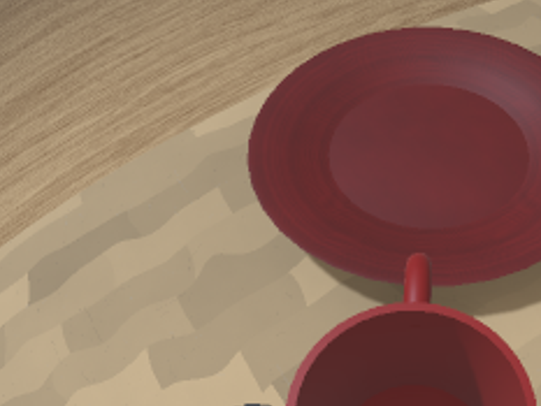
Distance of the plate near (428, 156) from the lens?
29.1 centimetres
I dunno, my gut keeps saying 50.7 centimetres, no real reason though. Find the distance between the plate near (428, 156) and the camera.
29.1 centimetres
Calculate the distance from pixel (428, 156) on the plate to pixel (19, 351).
28.2 centimetres
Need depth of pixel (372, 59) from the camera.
34.6 centimetres
